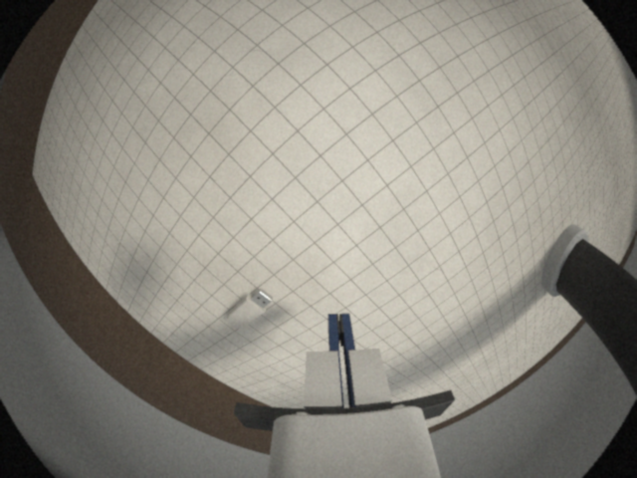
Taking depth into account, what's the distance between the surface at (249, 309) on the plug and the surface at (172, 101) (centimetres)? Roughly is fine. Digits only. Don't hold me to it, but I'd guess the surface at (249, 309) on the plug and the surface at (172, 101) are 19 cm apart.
16
